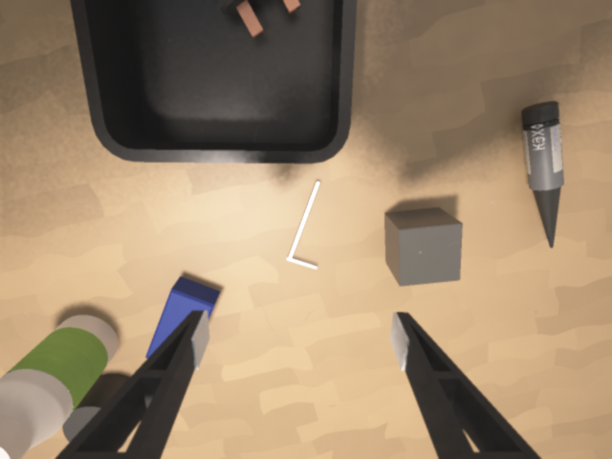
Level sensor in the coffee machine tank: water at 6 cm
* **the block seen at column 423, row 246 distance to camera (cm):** 20
